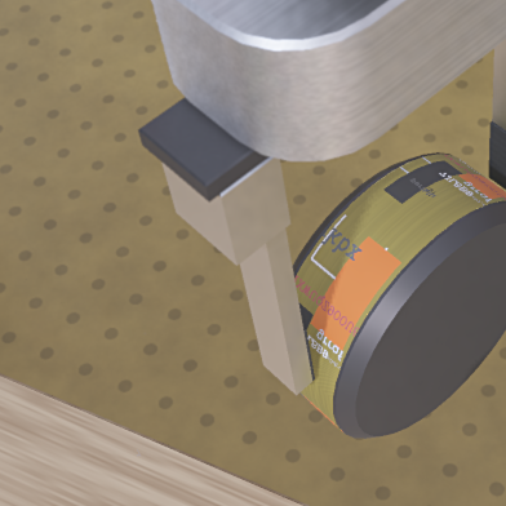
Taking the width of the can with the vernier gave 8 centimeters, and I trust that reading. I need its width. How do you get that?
Actual span ~ 8.0 cm (given)
Answer: 8.0 cm
